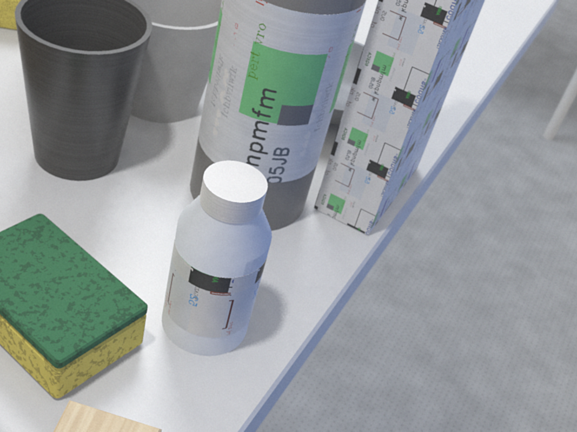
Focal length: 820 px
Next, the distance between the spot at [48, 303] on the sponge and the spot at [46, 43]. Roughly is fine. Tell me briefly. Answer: The distance is about 14 centimeters.
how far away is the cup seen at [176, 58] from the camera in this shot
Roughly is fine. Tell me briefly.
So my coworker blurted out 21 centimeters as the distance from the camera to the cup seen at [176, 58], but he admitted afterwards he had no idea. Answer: 53 centimeters or so.
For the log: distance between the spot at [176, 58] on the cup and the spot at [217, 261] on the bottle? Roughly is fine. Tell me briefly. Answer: It comes to 19 centimeters.
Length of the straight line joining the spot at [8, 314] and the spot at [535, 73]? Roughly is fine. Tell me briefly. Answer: That's roughly 228 centimeters.
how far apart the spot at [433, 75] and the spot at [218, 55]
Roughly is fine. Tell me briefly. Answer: roughly 12 centimeters
